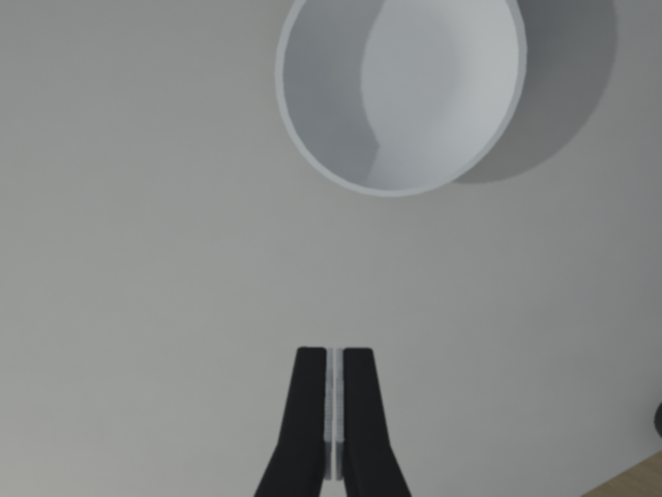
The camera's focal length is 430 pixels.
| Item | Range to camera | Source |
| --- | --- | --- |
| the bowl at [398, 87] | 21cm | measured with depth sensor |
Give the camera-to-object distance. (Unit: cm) 21cm.
